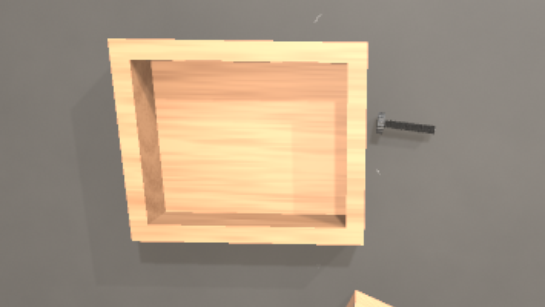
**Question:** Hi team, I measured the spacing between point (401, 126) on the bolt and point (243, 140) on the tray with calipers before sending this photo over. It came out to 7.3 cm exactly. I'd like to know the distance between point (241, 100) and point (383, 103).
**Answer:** 6.4 cm

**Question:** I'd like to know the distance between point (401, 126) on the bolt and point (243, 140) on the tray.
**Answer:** 7.3 cm

